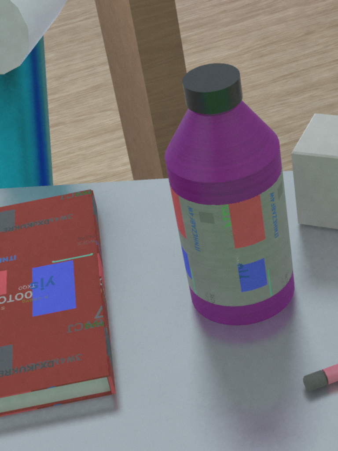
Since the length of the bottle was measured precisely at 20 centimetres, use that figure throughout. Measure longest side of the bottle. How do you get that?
Real span ~ 20.0 cm (from the question)
Answer: 20.0 cm
